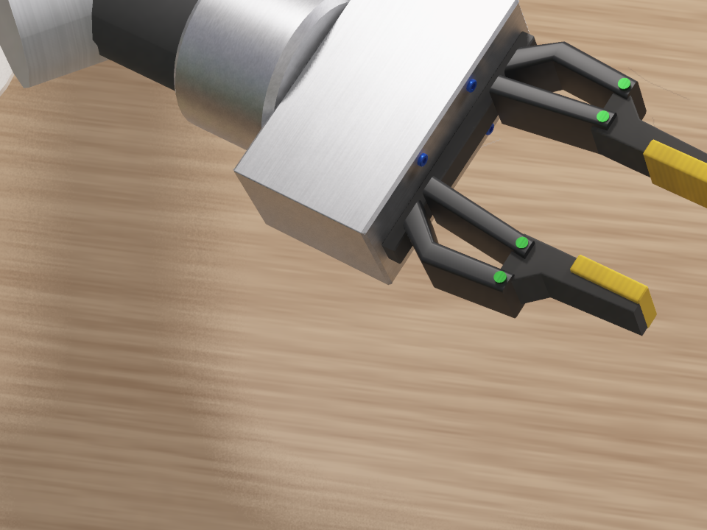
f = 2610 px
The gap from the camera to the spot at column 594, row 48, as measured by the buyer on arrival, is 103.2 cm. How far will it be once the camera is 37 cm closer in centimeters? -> 66.2
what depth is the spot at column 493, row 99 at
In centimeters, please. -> 74.9
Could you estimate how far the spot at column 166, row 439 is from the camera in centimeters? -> 93.7
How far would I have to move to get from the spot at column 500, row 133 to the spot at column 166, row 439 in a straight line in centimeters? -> 18.3
